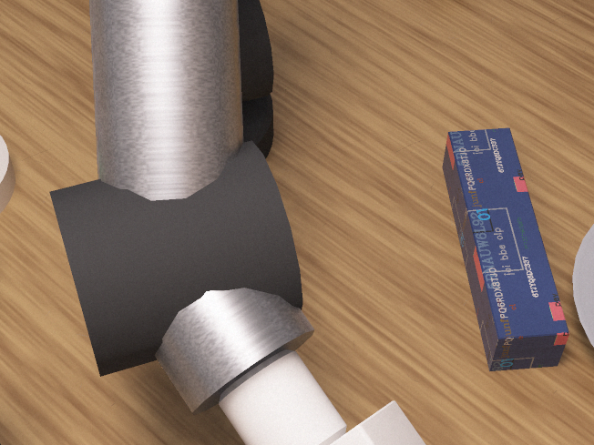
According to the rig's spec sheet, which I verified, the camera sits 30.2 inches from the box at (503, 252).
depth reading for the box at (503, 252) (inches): 30.2
